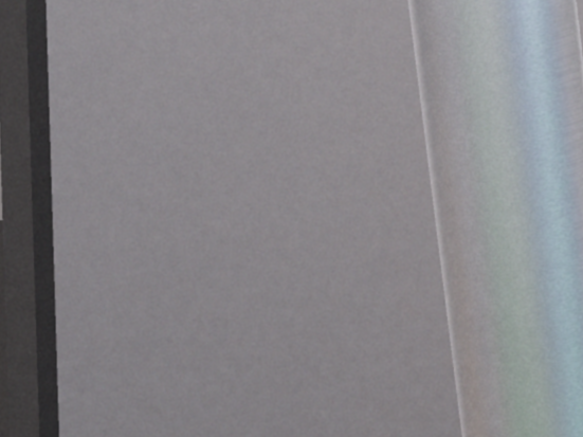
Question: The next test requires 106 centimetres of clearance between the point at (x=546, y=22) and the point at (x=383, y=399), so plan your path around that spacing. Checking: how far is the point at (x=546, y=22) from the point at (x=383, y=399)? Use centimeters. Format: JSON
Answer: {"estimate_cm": 88}

